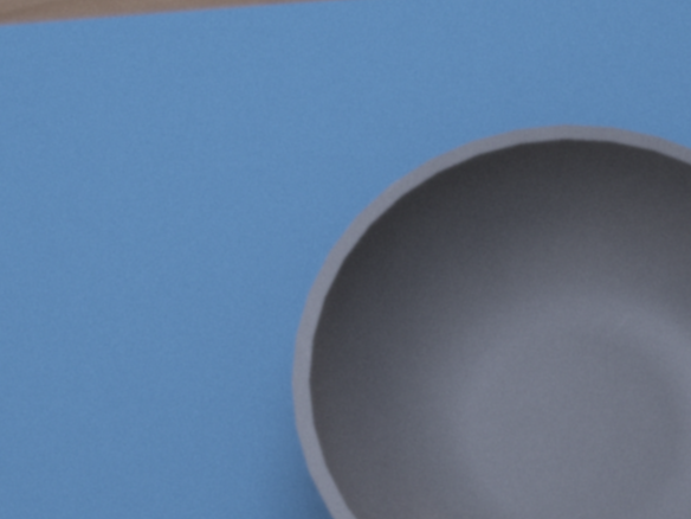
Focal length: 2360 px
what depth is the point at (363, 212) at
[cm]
approximately 43.4 cm
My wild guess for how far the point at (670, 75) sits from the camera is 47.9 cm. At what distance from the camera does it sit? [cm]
approximately 47.8 cm
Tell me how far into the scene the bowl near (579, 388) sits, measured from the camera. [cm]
approximately 44.3 cm
